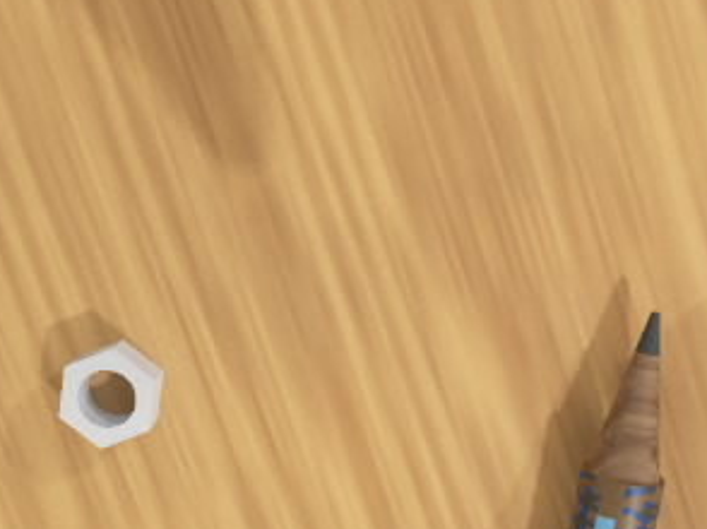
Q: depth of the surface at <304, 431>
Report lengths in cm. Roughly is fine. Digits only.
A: 19
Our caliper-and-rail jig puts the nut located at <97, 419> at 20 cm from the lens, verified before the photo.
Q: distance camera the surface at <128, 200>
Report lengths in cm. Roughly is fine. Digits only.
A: 20
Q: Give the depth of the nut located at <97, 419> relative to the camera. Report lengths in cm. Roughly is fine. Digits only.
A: 20
